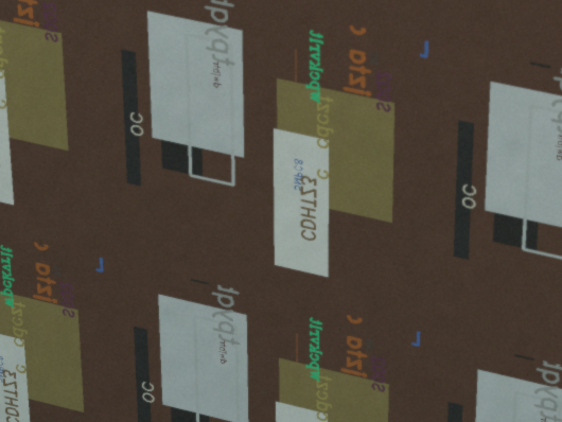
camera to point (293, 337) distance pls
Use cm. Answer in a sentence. Seen from the camera, point (293, 337) lies at a depth of 49.7 cm.
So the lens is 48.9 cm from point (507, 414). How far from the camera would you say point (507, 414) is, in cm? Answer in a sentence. Relative to the camera, point (507, 414) sits at a depth of 48.9 cm.
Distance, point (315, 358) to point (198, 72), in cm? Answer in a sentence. A string stretched from point (315, 358) to point (198, 72) would measure 5.6 cm.
